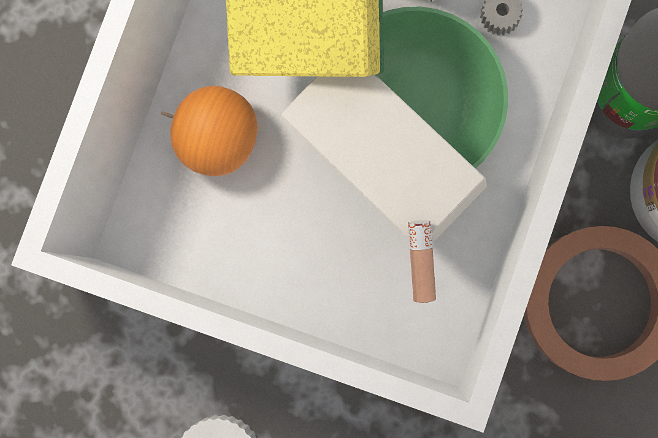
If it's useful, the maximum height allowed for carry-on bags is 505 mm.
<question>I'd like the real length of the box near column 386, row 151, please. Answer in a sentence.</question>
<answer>It measures roughly 129 mm.</answer>
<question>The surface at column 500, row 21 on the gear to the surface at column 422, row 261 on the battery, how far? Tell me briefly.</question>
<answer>Close to 196 mm.</answer>
